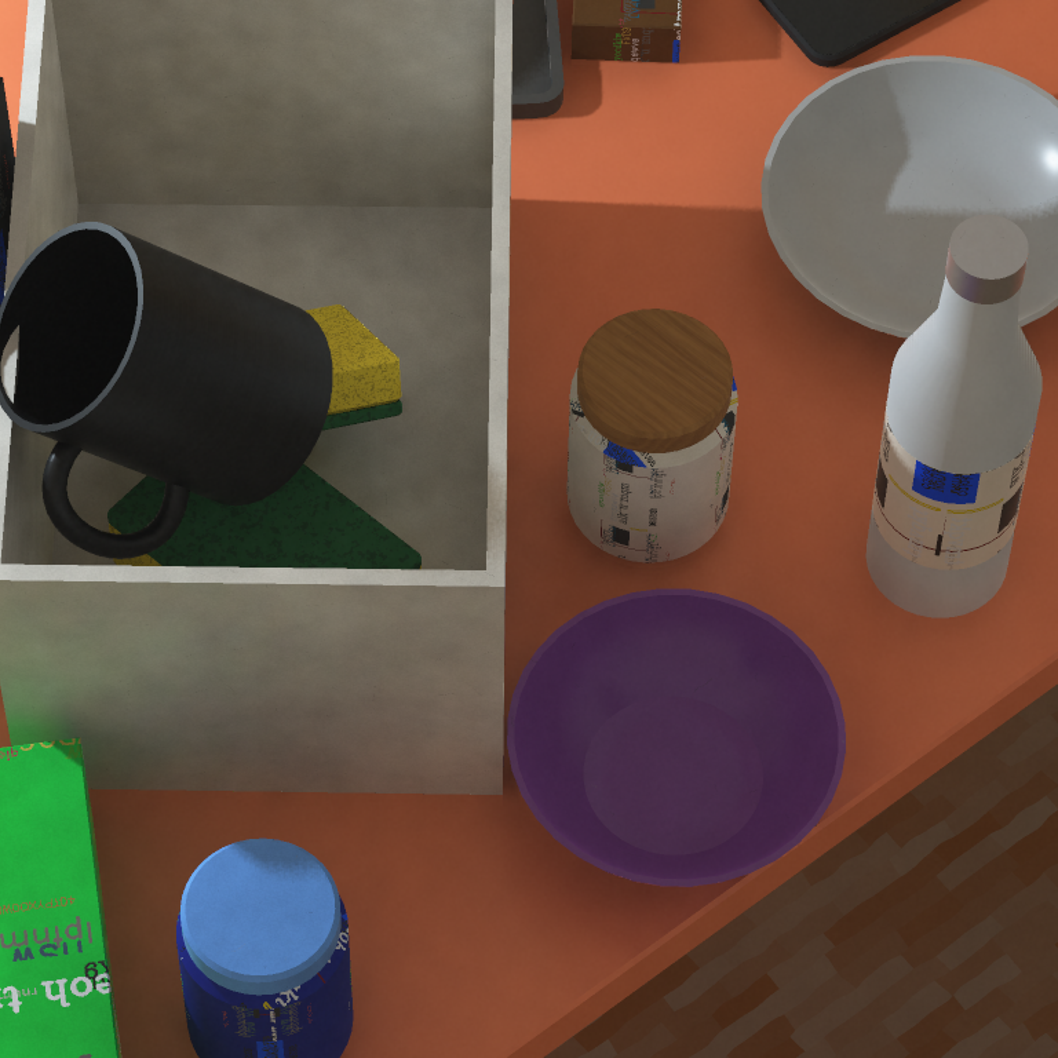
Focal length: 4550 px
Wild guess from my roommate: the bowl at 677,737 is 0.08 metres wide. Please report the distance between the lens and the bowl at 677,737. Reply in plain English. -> The camera depth at the bowl at 677,737 is 1.88 metres.
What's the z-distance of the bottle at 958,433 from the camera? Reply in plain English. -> The distance from the camera to the bottle at 958,433 is 1.79 metres.
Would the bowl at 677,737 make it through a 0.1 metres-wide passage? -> no
